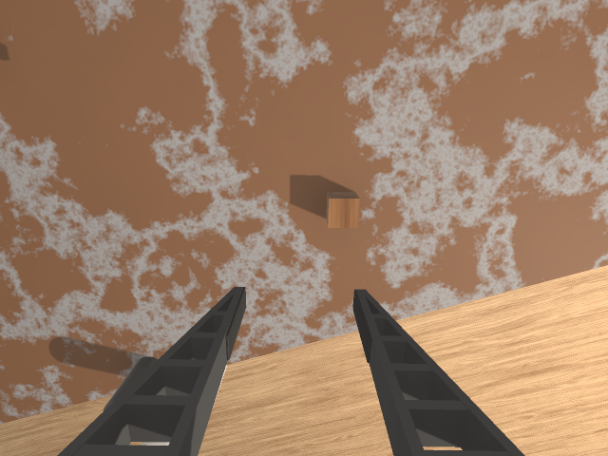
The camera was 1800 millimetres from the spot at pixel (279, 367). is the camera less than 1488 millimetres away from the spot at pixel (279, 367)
no
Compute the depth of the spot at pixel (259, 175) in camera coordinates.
approx. 425 millimetres
